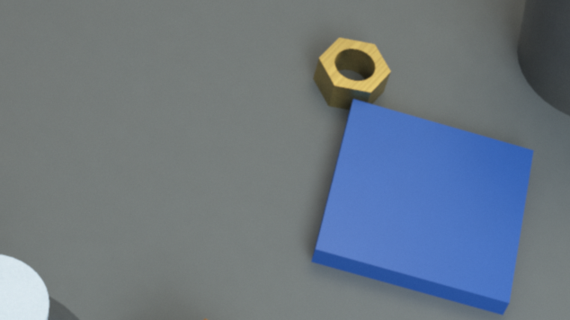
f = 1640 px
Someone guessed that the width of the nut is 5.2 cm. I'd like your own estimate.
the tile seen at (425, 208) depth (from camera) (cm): 63.2
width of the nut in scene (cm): 2.9
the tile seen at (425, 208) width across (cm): 7.6
